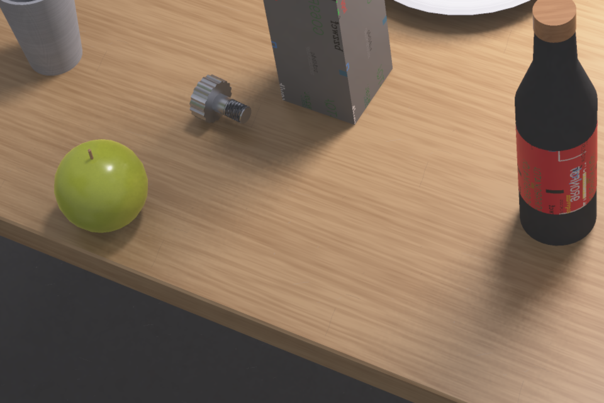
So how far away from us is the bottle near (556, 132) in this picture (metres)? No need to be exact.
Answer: 1.3 m
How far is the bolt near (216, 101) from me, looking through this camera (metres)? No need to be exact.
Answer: 1.5 m
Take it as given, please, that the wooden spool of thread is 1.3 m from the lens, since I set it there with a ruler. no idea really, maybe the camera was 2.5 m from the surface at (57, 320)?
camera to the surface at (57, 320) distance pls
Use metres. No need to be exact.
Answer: 2.6 m
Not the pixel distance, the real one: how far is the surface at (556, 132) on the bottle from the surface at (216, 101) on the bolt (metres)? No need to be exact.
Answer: 0.3 m
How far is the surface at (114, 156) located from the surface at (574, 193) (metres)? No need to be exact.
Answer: 0.4 m
